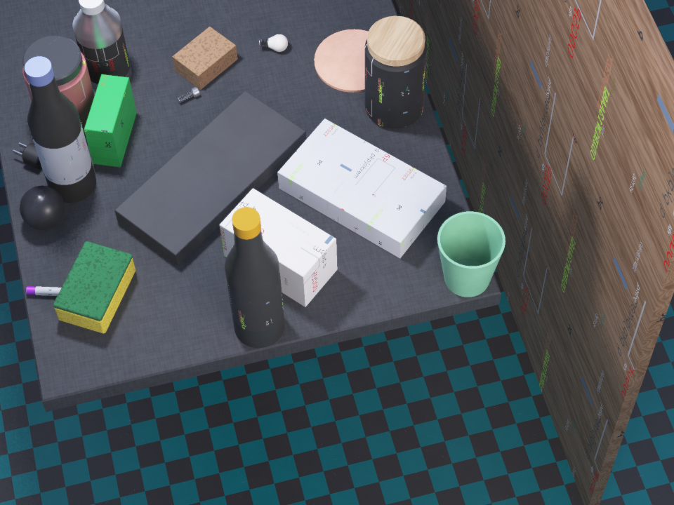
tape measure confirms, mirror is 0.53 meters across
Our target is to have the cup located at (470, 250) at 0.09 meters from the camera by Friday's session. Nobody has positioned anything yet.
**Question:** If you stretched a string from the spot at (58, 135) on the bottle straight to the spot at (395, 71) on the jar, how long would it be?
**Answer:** 0.41 meters

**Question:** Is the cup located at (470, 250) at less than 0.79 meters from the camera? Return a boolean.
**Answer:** false

